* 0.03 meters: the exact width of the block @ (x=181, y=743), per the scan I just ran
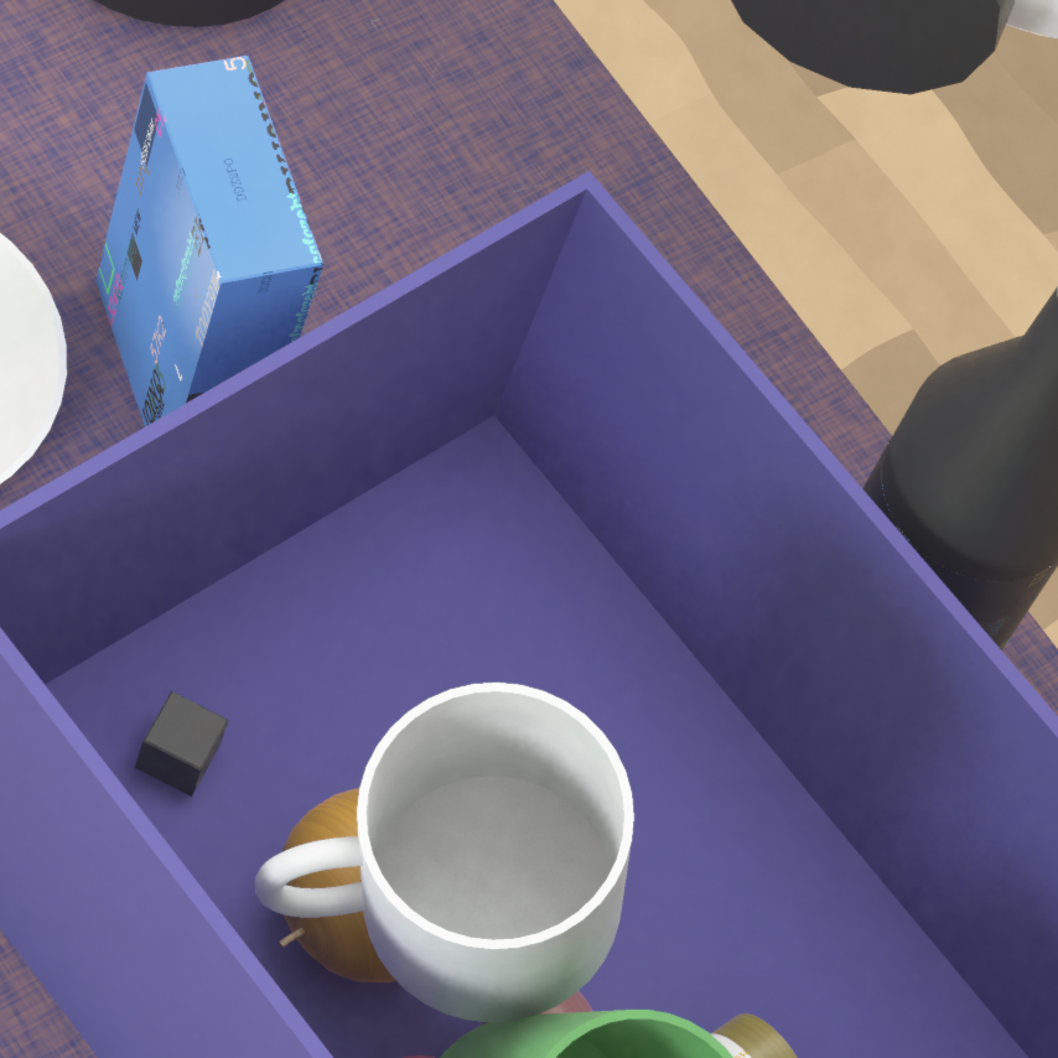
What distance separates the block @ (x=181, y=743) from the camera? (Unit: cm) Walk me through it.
Actual size = 3.0 cm (your figure)
Edge pixels: (150, 727), (211, 759)
Size in pixels = sqrt((211 - 150)**2 + (759 - 727)**2) = 69 px
Focal length ~ 4550 px
Distance = focal length * actual size / size in pixels = 4550 * 3.0 / 69 = 197.8 cm
